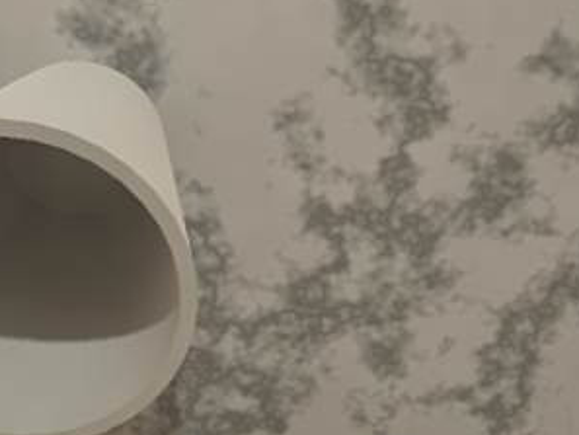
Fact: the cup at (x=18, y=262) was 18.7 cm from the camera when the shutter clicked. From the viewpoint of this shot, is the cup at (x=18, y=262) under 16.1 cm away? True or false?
False
